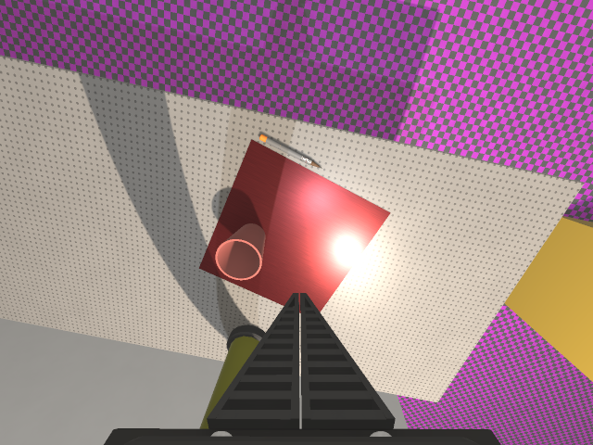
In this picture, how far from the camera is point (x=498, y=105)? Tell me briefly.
Approximately 102.9 cm.

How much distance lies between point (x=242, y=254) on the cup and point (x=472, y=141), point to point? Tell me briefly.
Just about 122 cm.

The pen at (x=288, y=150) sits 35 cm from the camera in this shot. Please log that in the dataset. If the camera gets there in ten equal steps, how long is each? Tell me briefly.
That would be 3.5 cm.

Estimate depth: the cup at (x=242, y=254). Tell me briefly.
39.4 cm from the camera.

